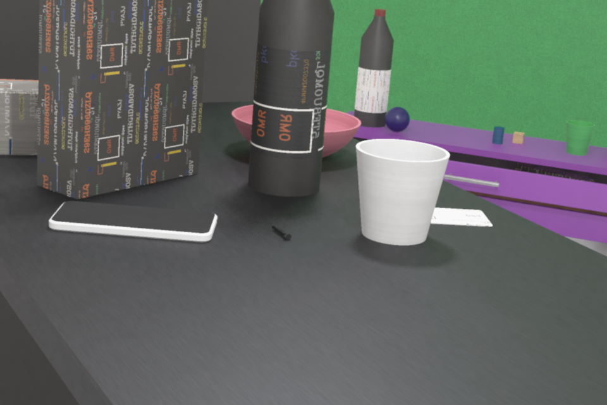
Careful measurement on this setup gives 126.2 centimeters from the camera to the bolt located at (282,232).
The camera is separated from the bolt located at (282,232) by 126.2 centimeters.
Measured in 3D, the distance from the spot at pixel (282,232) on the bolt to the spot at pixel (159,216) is 13.7 centimeters.
